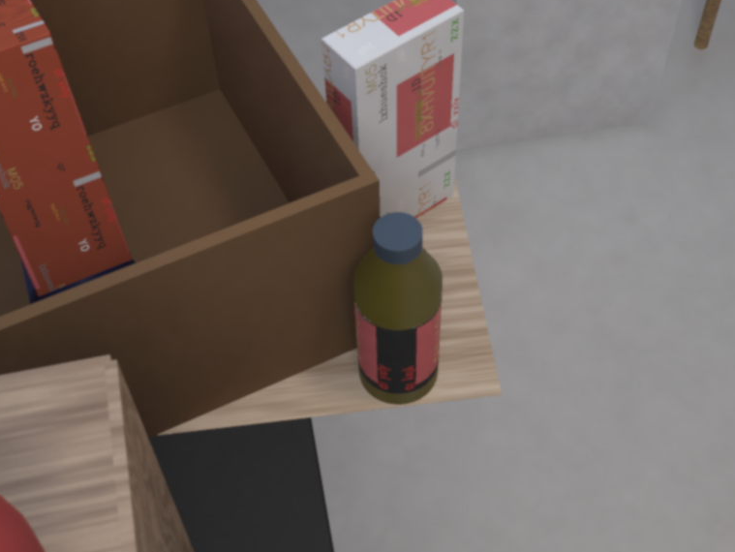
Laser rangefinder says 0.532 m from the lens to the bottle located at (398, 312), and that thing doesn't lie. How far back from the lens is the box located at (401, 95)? ~0.588 m
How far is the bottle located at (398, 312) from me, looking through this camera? 0.532 m
